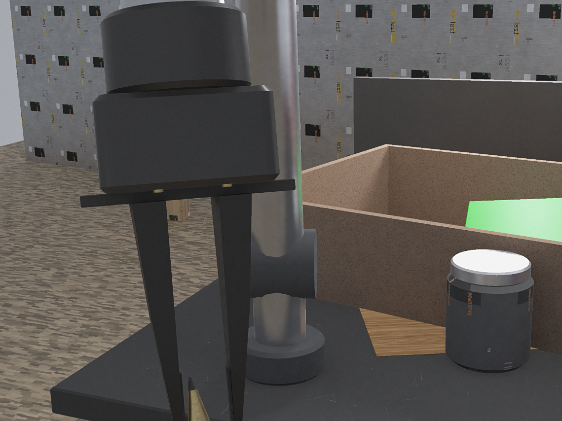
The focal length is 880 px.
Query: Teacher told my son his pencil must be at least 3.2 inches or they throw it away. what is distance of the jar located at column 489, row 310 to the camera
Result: 33.9 inches
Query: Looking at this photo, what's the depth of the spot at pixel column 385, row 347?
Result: 37.5 inches
